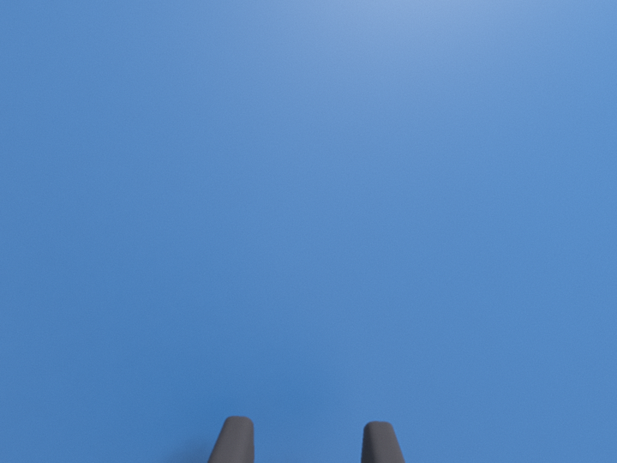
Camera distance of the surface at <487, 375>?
11.4 cm.

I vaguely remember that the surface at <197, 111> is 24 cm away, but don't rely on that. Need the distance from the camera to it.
8.9 cm.

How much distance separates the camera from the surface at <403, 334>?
10.6 cm.

